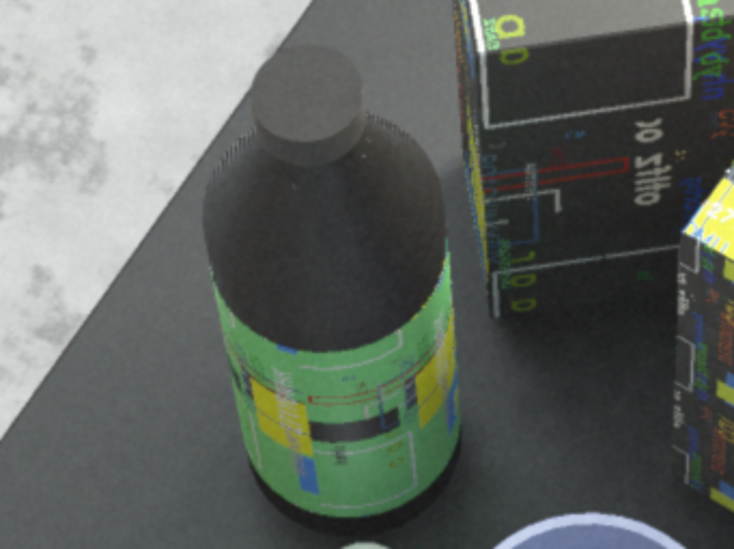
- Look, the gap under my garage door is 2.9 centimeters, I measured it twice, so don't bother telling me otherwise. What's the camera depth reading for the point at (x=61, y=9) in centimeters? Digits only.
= 226.2
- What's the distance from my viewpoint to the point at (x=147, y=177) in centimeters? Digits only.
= 220.3
